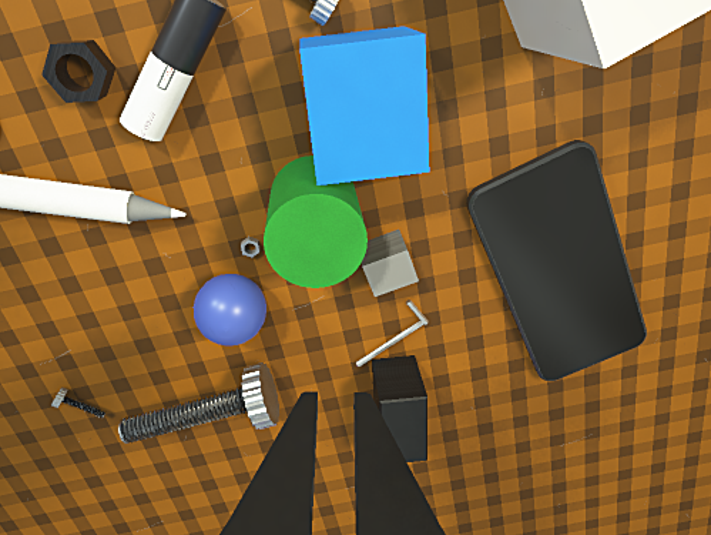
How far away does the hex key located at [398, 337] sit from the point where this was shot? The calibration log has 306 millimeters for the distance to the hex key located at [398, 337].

306 millimeters

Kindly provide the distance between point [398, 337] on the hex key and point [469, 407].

Around 74 millimeters

